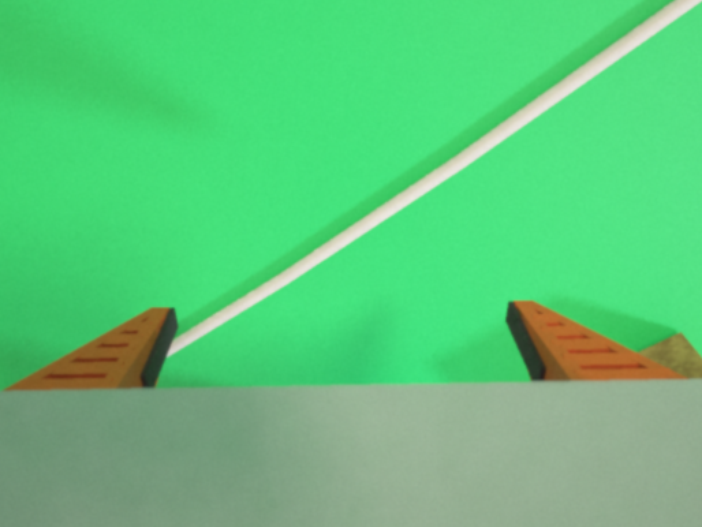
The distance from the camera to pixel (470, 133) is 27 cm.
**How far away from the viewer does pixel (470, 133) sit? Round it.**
27 cm

